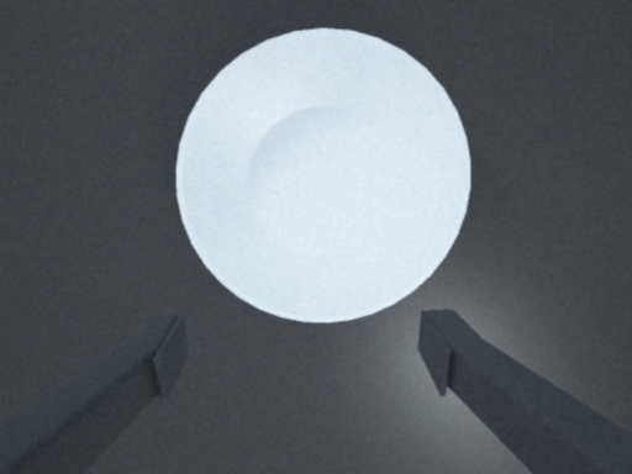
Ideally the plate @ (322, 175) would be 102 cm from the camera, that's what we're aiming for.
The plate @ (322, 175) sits 22 cm from the camera.
